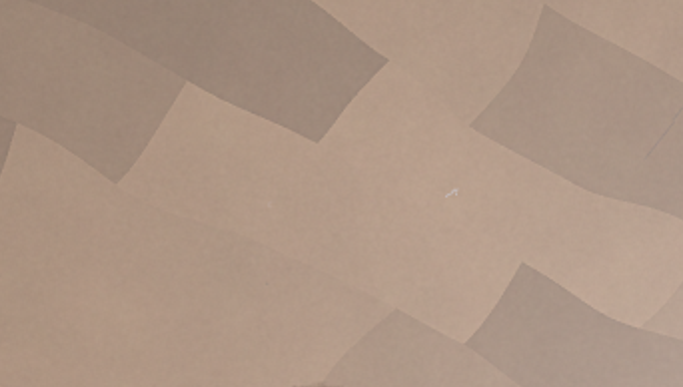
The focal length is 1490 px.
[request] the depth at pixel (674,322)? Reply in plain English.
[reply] About 46 cm from the camera.
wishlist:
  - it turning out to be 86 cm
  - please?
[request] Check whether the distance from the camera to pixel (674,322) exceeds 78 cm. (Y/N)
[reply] N
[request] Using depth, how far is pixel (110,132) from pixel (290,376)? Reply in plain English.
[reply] The distance is about 10 cm.
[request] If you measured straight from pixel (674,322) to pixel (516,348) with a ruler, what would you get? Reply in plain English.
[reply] About 5 cm apart.
